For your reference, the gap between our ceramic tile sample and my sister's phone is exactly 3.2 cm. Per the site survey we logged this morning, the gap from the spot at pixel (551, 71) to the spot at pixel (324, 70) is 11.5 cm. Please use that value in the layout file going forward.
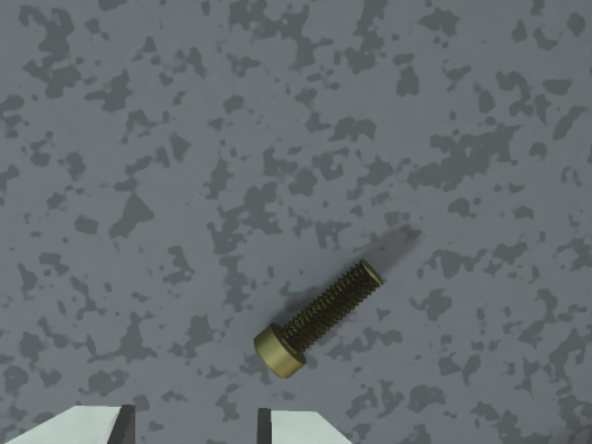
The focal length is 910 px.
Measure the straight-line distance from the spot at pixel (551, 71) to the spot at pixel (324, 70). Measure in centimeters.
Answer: 11.5 cm
